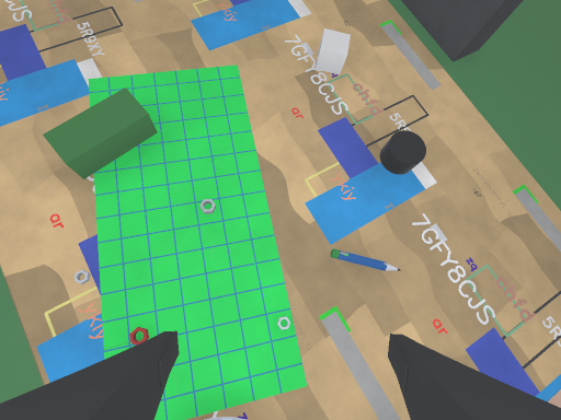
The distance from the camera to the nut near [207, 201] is 39 centimeters.
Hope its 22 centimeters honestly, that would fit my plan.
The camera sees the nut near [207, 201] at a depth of 39 centimeters.
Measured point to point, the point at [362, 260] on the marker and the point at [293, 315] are 10 centimeters apart.
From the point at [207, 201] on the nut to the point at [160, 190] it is 6 centimeters.
